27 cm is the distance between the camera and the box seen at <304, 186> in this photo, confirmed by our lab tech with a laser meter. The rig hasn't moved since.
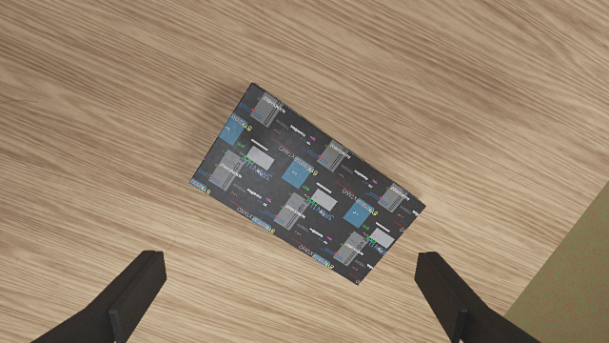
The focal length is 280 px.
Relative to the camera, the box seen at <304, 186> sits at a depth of 27 cm.
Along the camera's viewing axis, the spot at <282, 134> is 25.6 cm out.
